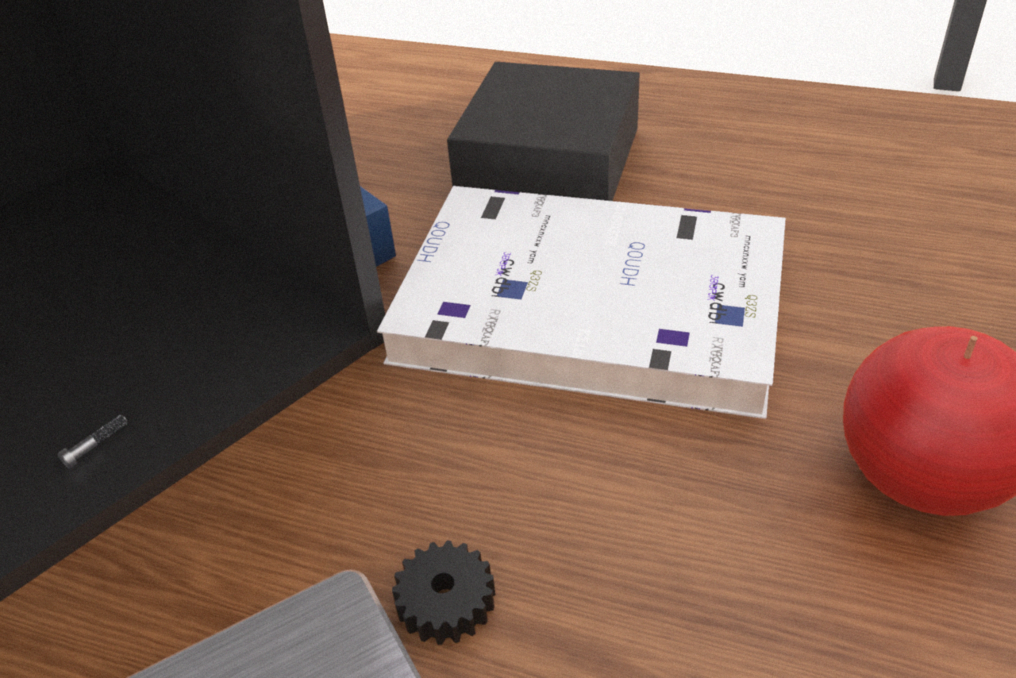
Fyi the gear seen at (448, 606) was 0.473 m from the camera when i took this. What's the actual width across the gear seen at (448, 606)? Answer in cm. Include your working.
Distance from the camera ≈ 47.3 cm, as given
Endpoints: (395, 600), (494, 585)
Size in pixels = √((494 − 395)² + (600 − 585)²) = 100 px
Focal length ≈ 940 px
Actual size = distance from the camera × size in pixels / focal length = 47.3 × 100 / 940 = 5.0 cm
